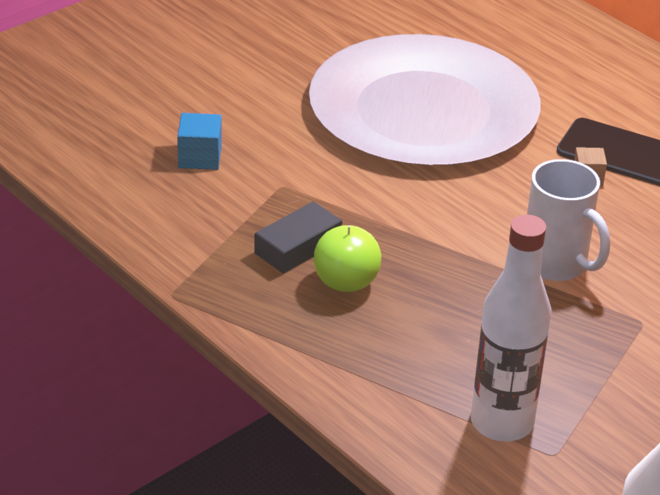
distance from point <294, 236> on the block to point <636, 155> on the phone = 1.4 ft
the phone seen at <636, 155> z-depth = 6.4 ft
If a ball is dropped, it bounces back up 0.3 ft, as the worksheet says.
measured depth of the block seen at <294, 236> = 5.9 ft
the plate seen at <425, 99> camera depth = 6.7 ft
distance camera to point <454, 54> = 6.9 ft
